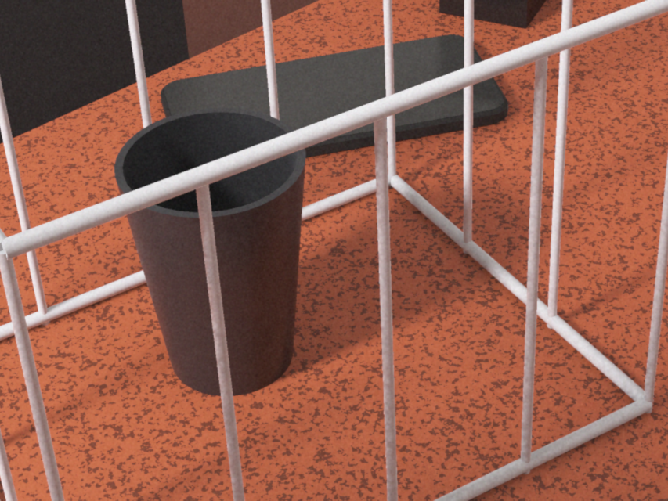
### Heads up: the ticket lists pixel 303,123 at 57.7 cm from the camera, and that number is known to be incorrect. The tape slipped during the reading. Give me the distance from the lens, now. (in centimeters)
73.4

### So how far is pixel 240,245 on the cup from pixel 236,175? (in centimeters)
5.9

